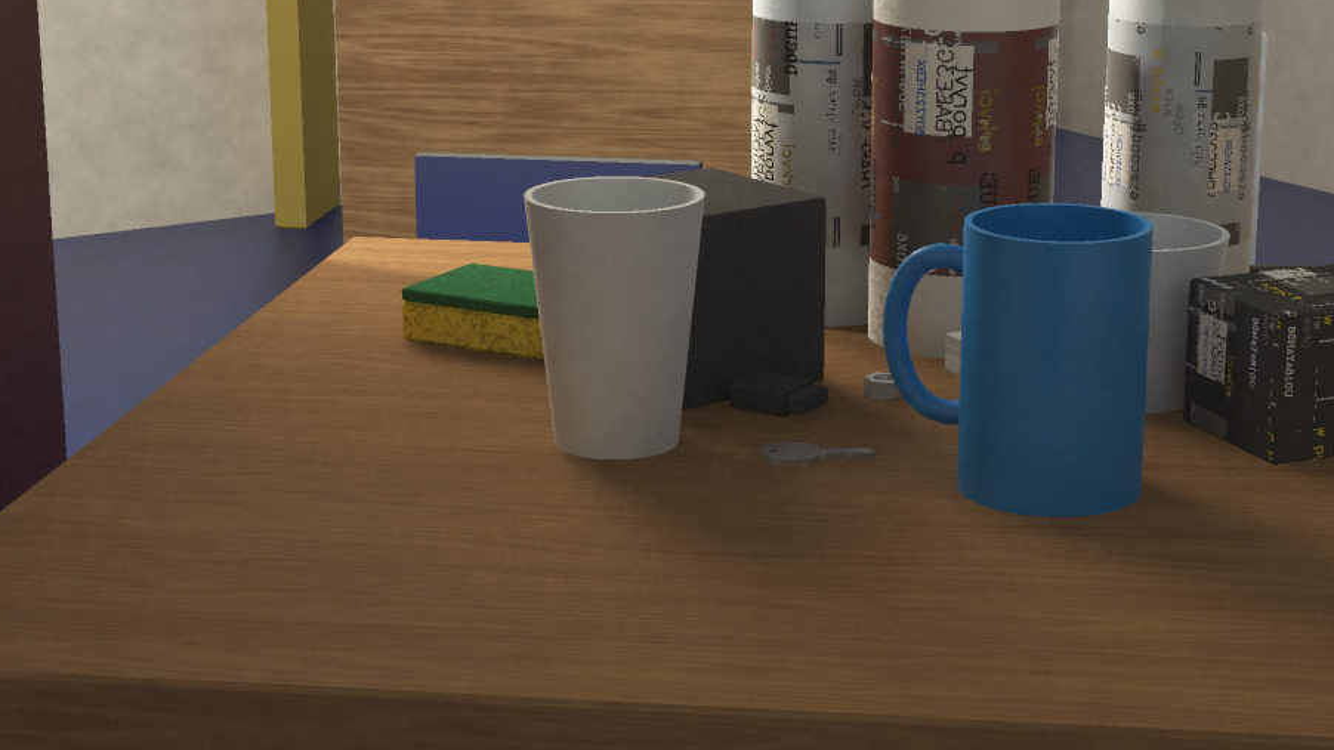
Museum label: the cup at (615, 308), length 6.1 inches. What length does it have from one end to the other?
6.1 inches
